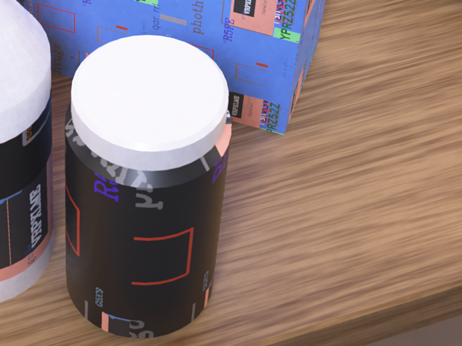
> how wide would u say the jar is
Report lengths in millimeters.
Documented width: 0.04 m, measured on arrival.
40 millimetres.
